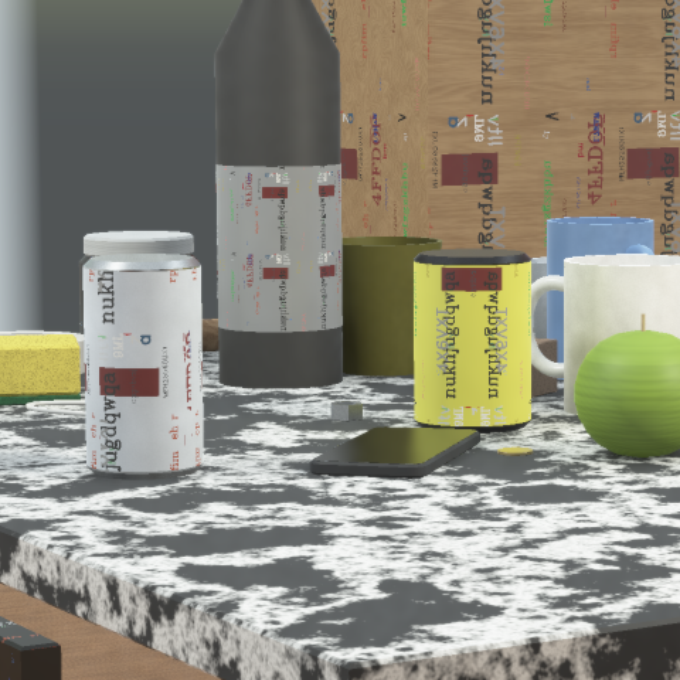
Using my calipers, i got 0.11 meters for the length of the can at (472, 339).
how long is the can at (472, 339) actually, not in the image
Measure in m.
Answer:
0.11
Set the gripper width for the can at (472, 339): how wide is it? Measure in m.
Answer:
0.07
